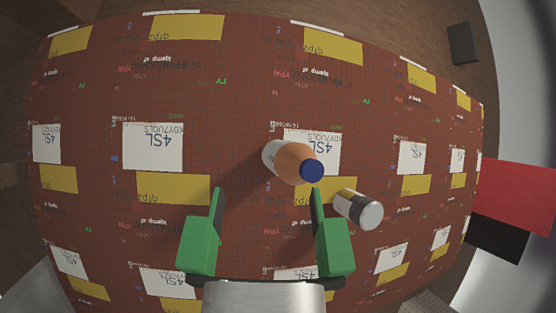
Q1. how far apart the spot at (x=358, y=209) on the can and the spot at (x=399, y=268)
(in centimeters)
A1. 49.3 centimeters

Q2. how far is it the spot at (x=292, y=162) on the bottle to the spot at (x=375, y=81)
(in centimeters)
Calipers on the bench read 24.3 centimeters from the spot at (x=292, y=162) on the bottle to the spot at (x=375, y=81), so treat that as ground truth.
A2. 24.3 centimeters

